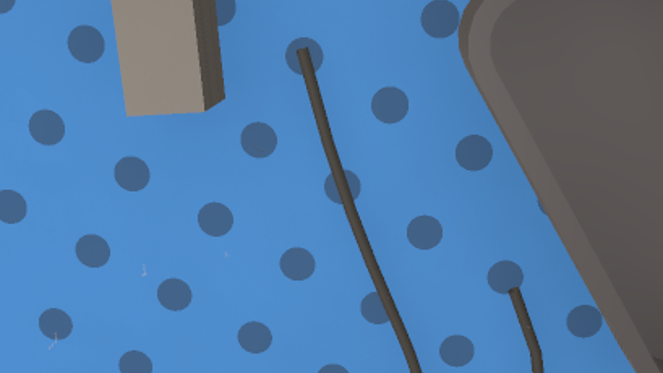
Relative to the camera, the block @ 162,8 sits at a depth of 218 mm.
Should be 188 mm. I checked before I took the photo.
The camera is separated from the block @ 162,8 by 188 mm.
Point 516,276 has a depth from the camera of 224 mm.
